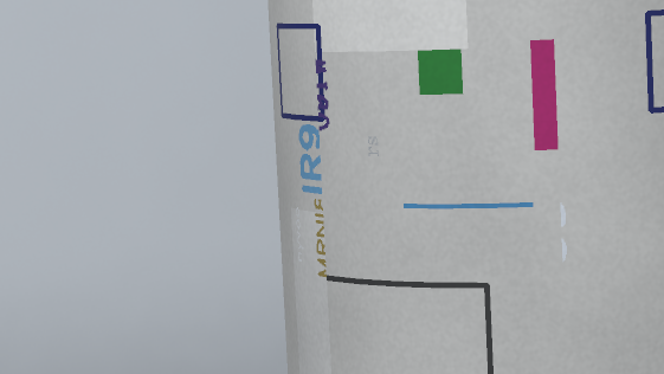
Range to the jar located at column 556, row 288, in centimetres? 33.6 centimeters.
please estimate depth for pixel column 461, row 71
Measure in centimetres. 33.6 centimeters.
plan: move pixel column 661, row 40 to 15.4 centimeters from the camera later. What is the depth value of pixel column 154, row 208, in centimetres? 62.7 centimeters.
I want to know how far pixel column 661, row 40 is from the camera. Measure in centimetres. 33.5 centimeters.
